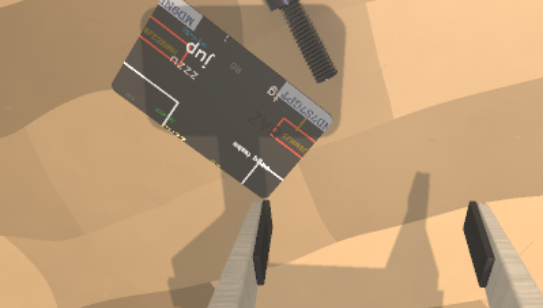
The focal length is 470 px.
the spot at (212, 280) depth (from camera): 25.2 cm.
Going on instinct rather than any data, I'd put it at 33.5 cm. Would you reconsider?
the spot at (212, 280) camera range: 25.2 cm.
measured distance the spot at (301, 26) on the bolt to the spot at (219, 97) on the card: 5.2 cm.
